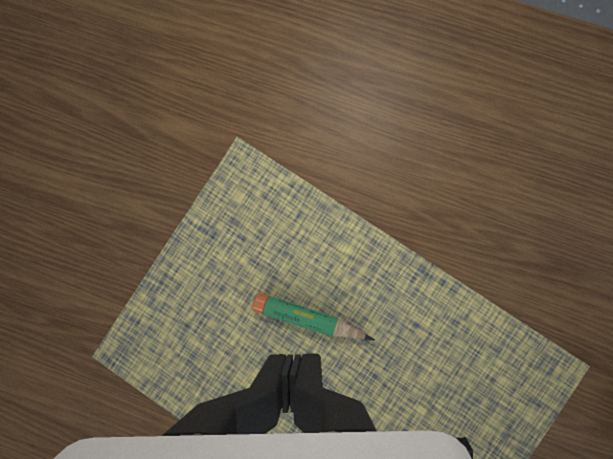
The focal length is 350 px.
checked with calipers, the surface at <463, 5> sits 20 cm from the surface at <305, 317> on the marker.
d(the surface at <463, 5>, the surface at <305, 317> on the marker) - 20 cm.
